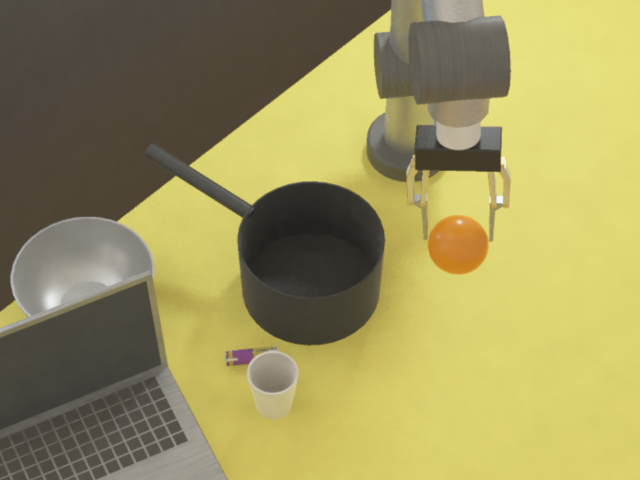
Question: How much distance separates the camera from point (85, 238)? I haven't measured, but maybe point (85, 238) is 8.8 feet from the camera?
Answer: 7.8 feet

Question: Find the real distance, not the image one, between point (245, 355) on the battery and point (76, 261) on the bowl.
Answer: 0.9 feet

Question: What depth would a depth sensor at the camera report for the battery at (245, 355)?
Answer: 7.5 feet

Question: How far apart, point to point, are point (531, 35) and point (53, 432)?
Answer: 3.3 feet

